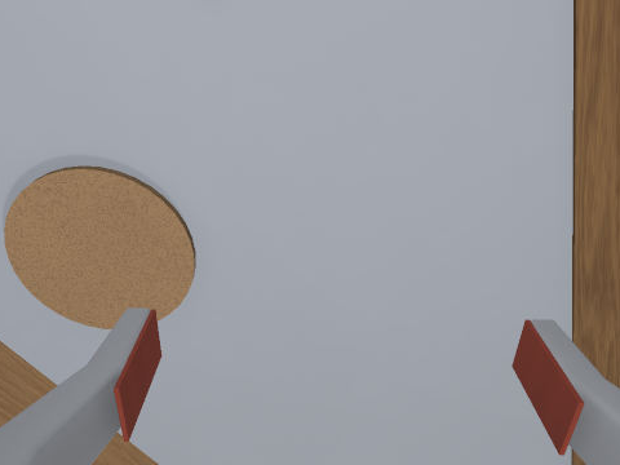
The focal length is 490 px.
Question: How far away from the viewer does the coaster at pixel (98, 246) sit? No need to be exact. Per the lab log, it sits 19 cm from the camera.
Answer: 19 cm.

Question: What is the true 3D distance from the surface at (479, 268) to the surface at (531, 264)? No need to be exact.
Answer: I get 2 cm.

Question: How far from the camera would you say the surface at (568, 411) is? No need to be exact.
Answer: The depth is 8 cm.

